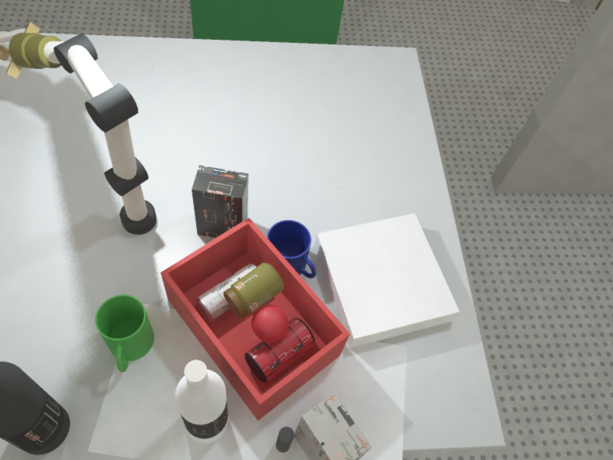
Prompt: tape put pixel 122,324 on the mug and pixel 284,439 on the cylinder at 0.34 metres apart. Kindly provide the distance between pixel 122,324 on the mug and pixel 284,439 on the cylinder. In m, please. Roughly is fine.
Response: Between pixel 122,324 on the mug and pixel 284,439 on the cylinder, the distance is 0.34 metres.

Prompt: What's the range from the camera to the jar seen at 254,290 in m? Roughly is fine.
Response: The distance from the camera to the jar seen at 254,290 is 0.87 metres.

